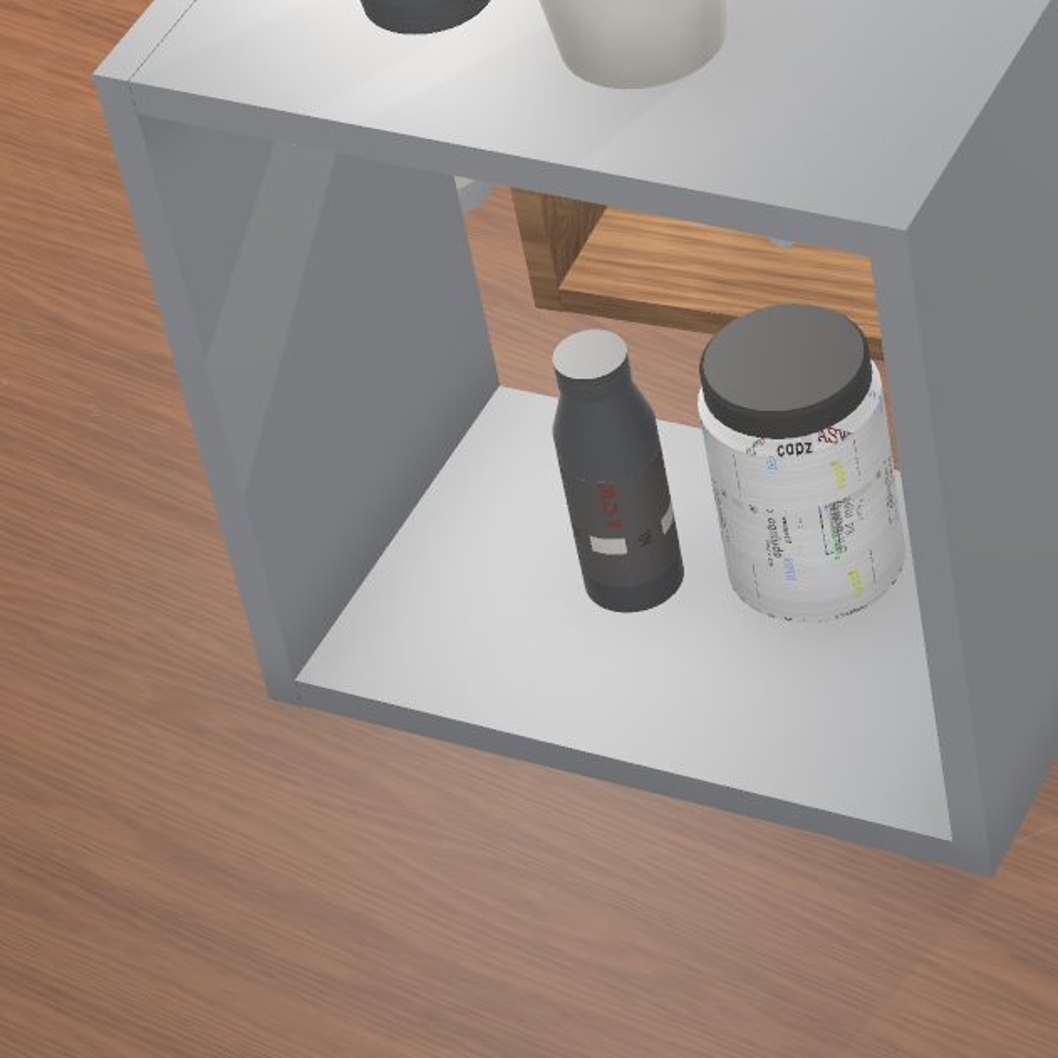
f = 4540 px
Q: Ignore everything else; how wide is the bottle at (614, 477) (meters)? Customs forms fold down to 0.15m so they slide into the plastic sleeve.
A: 0.04
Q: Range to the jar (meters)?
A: 1.8
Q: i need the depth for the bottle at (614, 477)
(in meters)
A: 1.83
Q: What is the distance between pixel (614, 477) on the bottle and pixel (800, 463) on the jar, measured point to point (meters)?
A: 0.08
